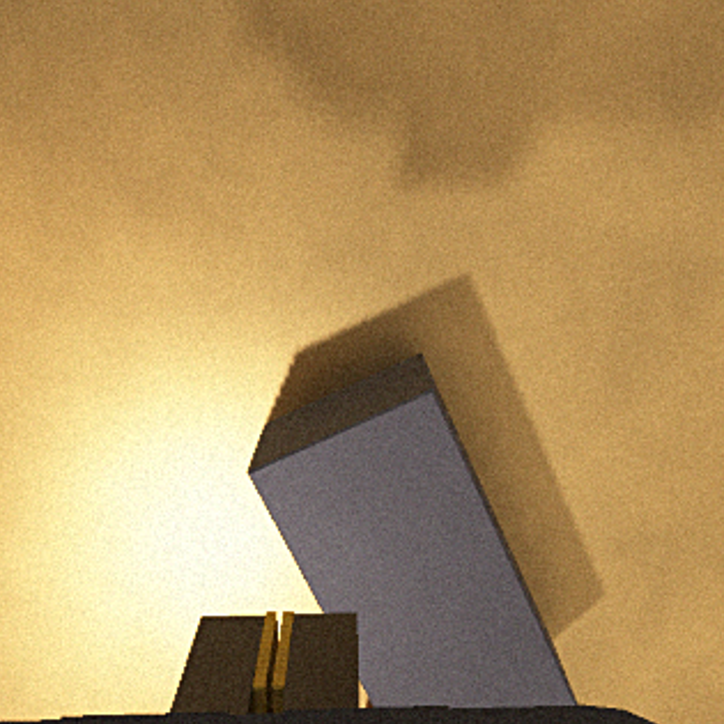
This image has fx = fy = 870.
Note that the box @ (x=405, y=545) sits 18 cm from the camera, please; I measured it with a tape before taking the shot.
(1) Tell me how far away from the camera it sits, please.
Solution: 18 cm.
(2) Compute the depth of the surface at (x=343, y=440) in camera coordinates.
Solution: Roughly 17.5 cm.
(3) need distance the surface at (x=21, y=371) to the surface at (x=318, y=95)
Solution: Roughly 9.4 cm.
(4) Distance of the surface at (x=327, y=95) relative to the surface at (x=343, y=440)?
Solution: Roughly 7.7 cm.
